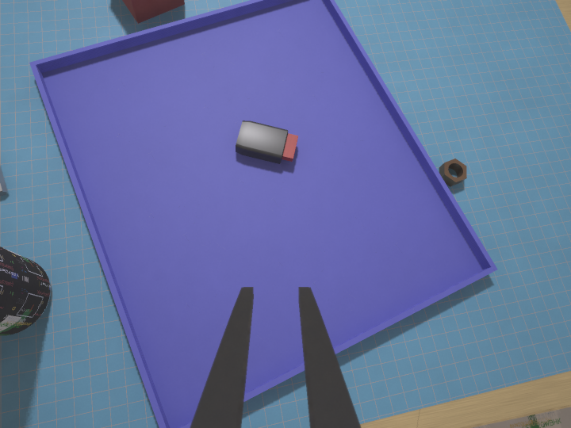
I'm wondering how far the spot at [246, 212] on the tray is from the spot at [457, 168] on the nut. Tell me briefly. approx 18.3 cm
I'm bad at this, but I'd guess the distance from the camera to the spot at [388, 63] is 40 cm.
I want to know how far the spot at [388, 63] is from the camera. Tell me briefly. The spot at [388, 63] sits about 38.5 cm away.
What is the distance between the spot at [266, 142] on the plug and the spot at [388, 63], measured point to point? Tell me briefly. About 15.1 cm.
